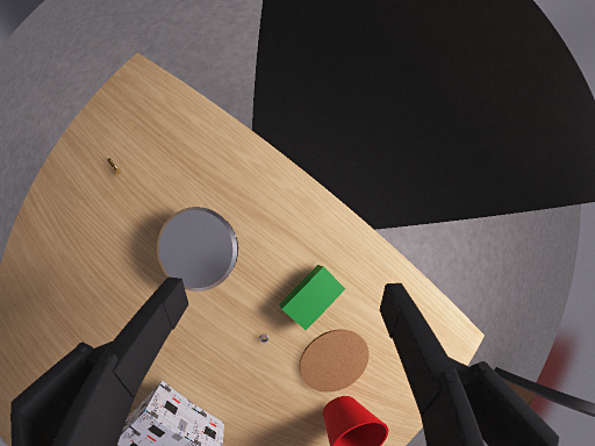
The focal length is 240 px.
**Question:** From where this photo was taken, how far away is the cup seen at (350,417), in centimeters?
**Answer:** around 21.4 cm

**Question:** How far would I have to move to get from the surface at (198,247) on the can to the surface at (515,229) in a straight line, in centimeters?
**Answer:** around 262.5 cm

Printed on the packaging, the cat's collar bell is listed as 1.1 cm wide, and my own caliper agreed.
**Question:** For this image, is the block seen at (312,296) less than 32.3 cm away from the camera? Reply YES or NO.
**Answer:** YES

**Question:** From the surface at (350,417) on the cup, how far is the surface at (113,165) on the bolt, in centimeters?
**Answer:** around 41.8 cm

